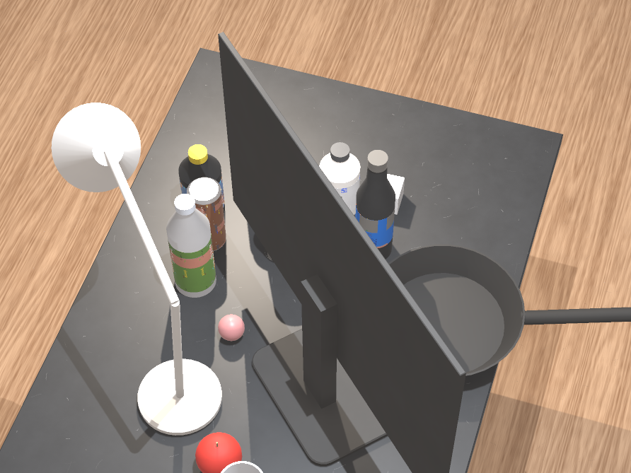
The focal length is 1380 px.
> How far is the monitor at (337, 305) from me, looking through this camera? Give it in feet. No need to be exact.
around 6 ft
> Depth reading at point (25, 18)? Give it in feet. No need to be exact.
around 12 ft
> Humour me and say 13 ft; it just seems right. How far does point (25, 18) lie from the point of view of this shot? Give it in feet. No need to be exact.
around 12 ft
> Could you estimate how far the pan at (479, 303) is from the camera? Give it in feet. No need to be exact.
around 7 ft
